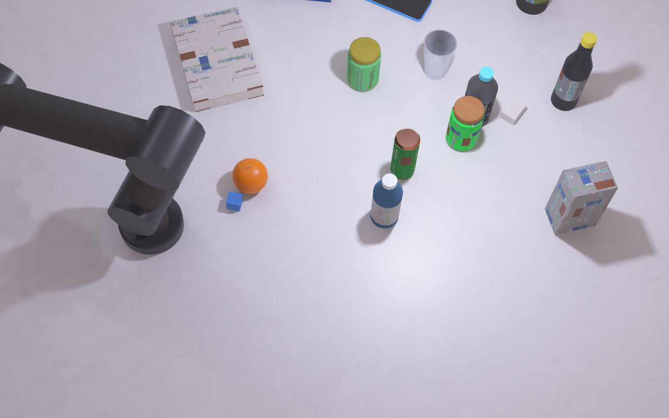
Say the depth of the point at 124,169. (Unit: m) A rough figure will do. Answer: 2.1 m
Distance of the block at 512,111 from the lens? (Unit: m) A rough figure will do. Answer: 2.2 m
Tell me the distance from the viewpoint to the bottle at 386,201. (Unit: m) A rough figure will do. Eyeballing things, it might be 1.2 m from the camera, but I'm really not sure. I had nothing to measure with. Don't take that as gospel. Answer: 1.9 m
